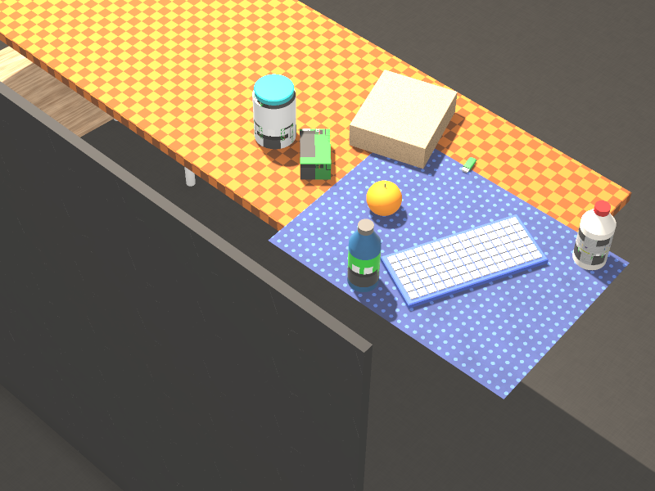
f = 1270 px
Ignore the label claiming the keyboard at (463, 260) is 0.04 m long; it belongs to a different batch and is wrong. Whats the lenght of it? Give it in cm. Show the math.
Distance from the camera ~ 246.7 cm
Edges: (394, 282), (532, 237)
Apparent size = sqrt((532 - 394)**2 + (282 - 237)**2) = 145 px
Real size = distance from the camera * apparent size / focal length = 246.7 * 145 / 1270 = 28.2 cm
